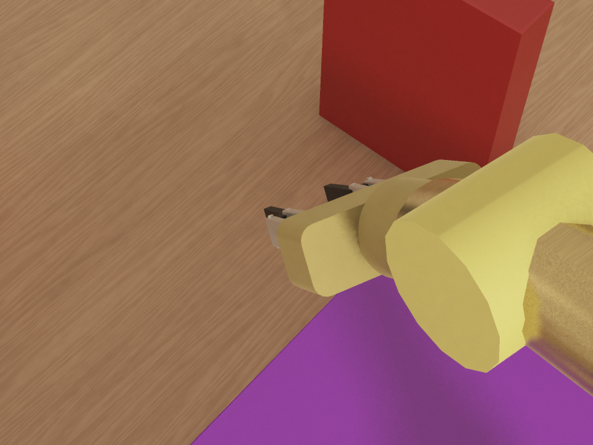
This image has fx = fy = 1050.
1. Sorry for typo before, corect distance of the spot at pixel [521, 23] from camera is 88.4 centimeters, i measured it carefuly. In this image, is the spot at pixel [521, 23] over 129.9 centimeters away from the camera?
Nope
